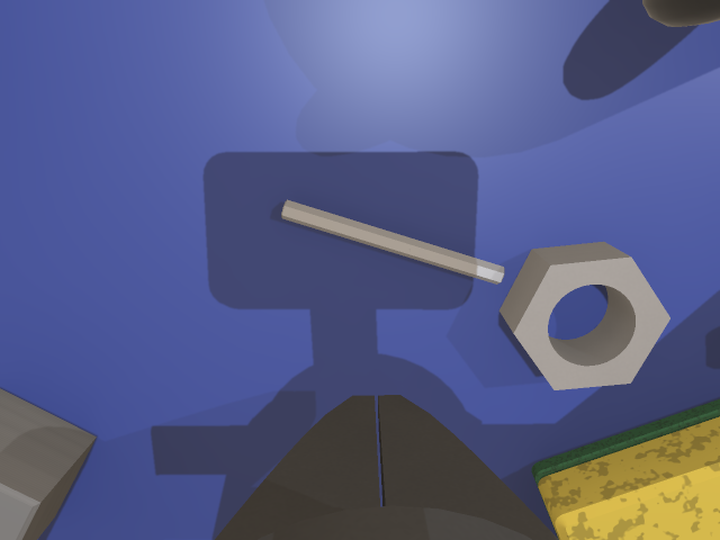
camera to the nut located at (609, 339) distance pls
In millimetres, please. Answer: 149
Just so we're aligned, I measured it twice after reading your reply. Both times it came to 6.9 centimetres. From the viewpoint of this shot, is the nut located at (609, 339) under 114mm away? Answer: yes
